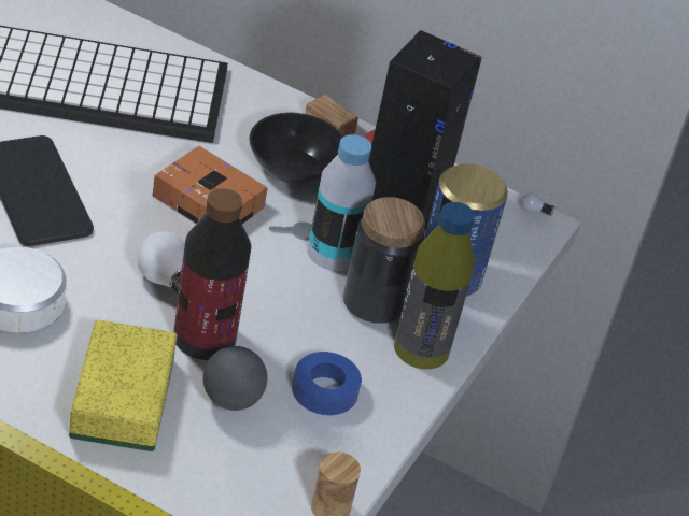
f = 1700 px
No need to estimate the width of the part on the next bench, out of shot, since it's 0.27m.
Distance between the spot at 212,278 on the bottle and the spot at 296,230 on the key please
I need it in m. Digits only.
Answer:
0.23
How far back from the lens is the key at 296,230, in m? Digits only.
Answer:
1.69
